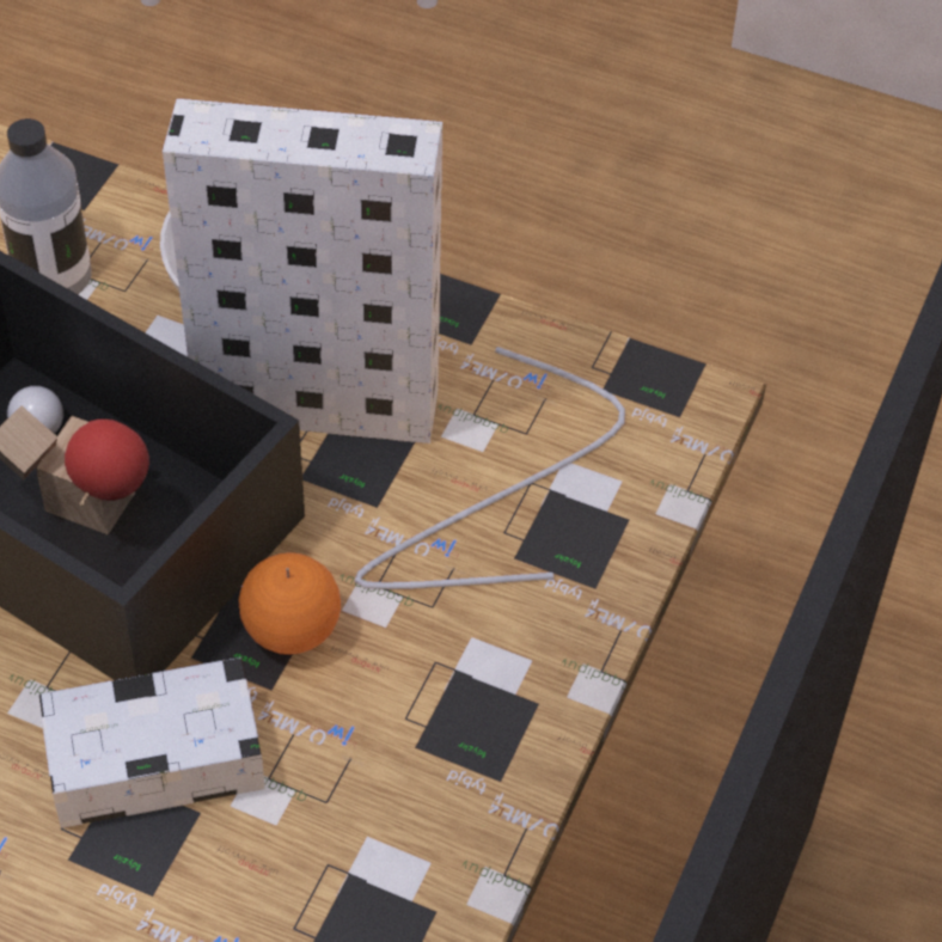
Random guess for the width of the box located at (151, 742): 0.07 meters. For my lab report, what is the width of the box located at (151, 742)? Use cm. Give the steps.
Depth: about 157.0 cm
Endpoints: (139, 677), (163, 807)
Apparent size = sqrt((163 - 139)^2 + (807 - 677)^2) = 132 px
Focal length: about 2240 px
True size = depth * apparent size / focal length = 157.0 * 132 / 2240 = 9.3 cm
